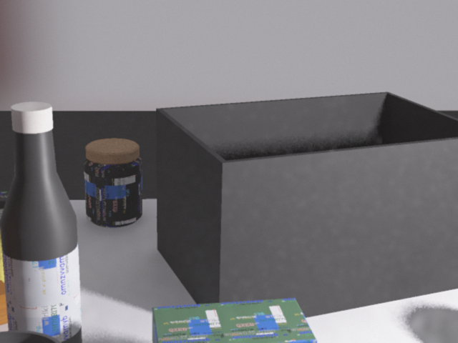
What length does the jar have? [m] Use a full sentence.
Along its longest axis, the jar measures 0.112 m.
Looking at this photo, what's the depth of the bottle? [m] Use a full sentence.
The bottle sits 0.569 m from the camera.
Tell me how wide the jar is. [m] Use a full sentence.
For the jar, the width is 0.069 m.
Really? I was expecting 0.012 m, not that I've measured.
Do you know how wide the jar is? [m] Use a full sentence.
Width-wise, the jar comes in at 0.069 m.
